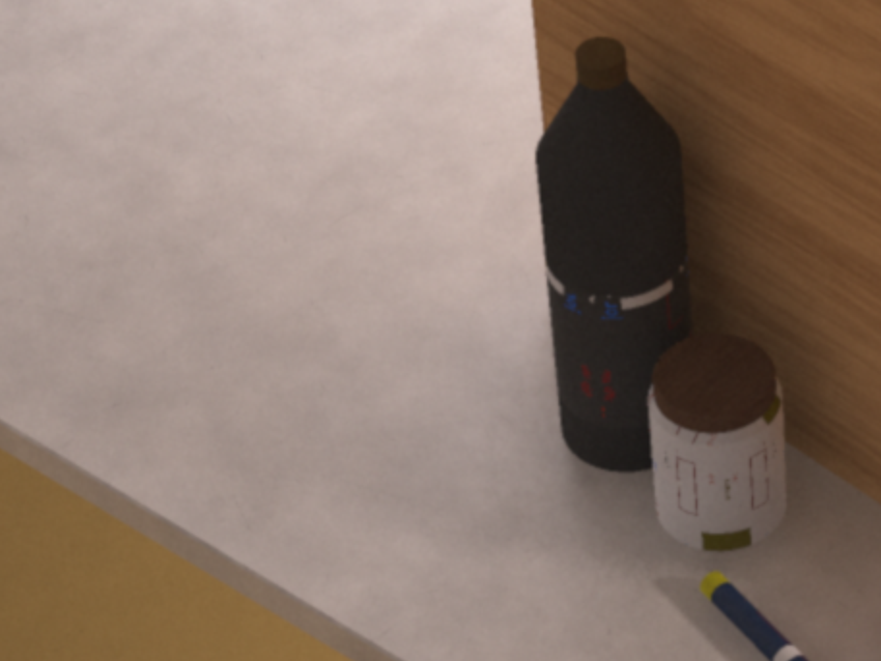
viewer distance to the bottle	7.7 ft
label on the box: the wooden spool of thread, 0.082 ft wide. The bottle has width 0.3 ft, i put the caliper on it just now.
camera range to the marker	8.3 ft
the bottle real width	0.3 ft
